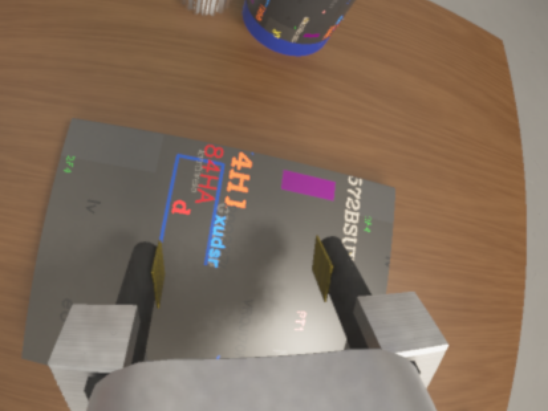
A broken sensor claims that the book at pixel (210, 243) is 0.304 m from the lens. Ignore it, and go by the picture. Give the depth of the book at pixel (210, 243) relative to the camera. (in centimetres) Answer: Roughly 19.4 centimetres
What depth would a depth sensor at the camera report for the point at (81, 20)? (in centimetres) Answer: Roughly 20.9 centimetres
